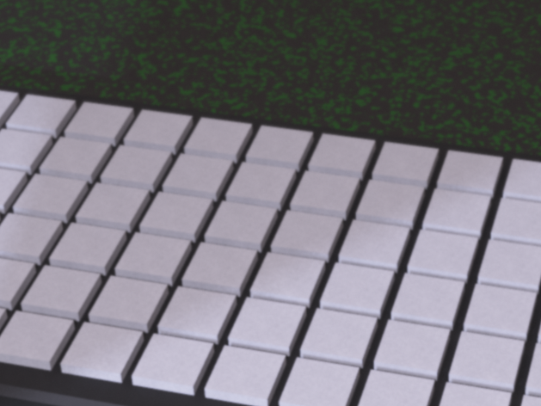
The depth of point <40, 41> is 55.4cm.
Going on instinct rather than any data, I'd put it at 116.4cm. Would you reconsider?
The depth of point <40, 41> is 55.4cm.
